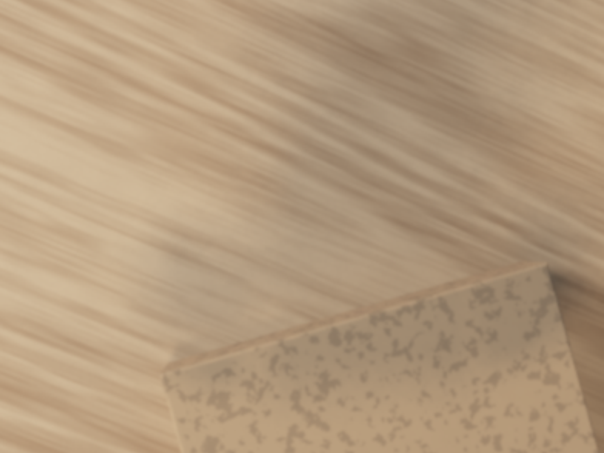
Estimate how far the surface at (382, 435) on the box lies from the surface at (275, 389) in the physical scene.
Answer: ~0.036 m
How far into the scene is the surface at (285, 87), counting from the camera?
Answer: ~0.257 m
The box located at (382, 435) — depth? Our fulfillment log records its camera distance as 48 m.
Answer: 48 m can't be right. It looks like about 0.229 m.
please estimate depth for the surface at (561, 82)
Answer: ~0.263 m
